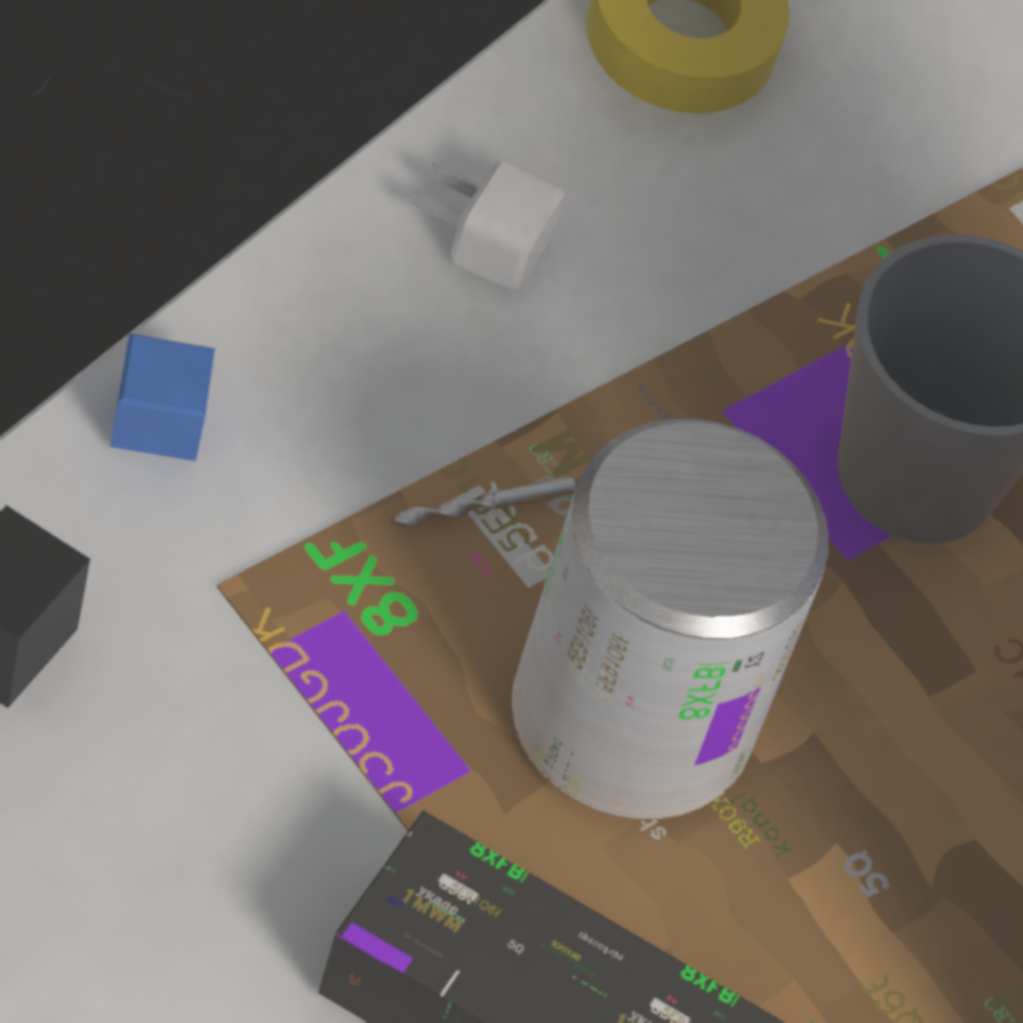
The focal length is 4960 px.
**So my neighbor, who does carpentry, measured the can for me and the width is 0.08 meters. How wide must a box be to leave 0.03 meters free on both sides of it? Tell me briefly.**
That would be 0.14 meters.

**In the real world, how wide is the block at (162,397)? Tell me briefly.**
0.03 meters wide.

